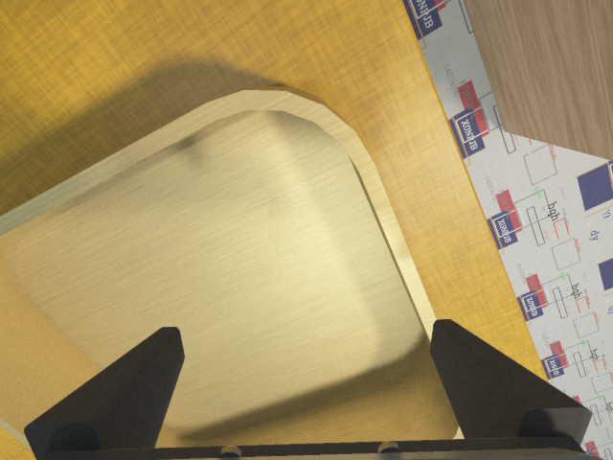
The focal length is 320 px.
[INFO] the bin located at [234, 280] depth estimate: 24.5cm.
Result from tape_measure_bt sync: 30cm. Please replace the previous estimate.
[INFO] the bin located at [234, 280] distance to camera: 30cm.
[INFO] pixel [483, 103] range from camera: 97.5cm.
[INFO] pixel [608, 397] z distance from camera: 150.9cm.
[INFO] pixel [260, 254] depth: 28.8cm.
